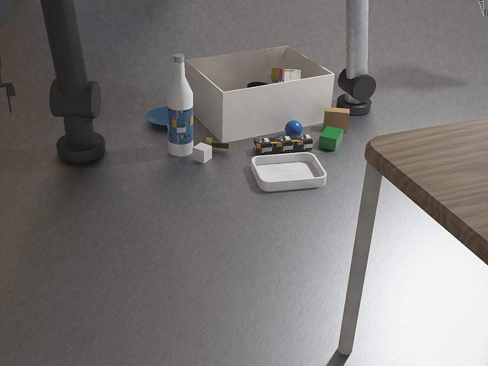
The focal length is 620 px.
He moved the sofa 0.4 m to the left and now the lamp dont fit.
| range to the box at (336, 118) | 2.02 m |
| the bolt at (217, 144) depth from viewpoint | 1.89 m |
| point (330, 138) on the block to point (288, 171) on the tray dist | 0.21 m |
